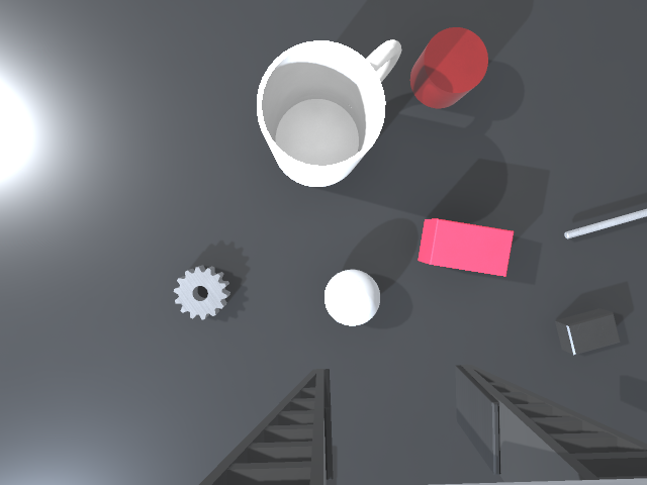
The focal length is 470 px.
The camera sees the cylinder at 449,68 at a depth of 0.33 m.
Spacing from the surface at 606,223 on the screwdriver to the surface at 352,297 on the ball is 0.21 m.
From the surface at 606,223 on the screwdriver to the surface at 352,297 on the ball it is 0.21 m.
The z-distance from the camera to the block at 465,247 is 0.34 m.
